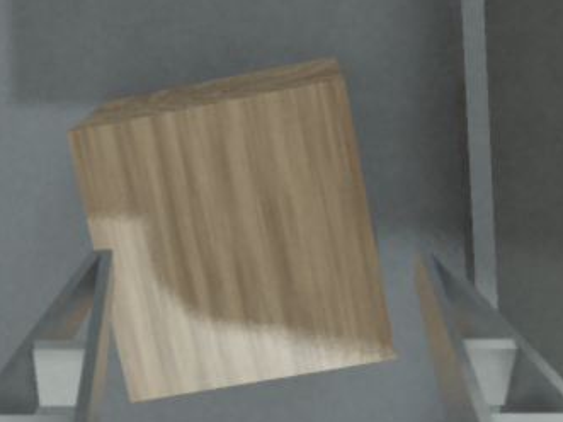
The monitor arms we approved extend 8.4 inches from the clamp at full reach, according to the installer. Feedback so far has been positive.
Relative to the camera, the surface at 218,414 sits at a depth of 9.8 inches.
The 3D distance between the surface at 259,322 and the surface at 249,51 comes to 2.5 inches.
